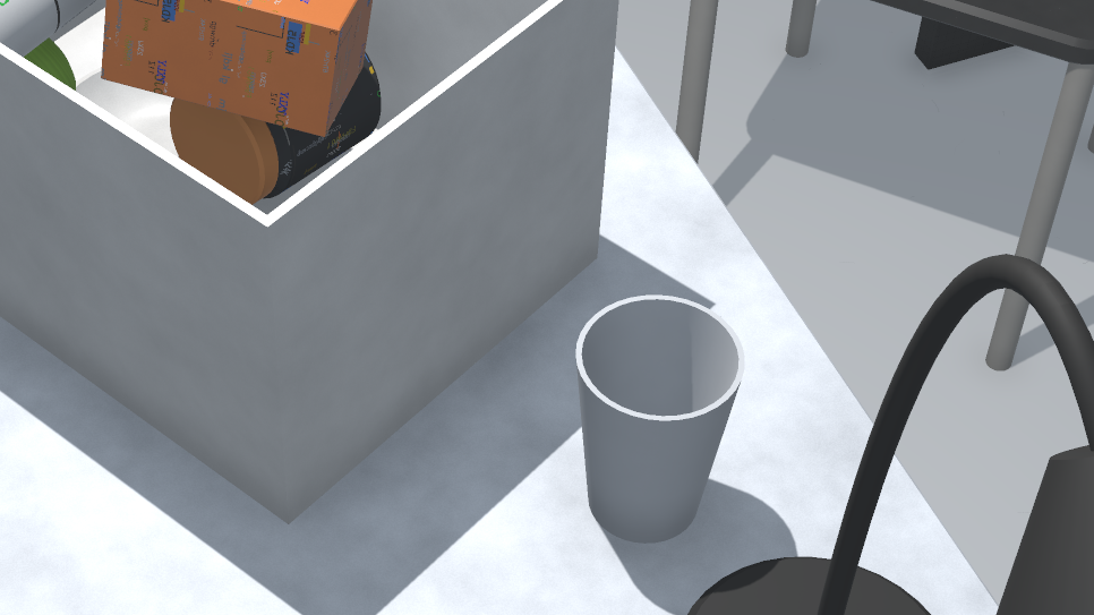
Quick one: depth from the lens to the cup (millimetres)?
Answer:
1197
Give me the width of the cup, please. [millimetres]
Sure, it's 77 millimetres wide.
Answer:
77
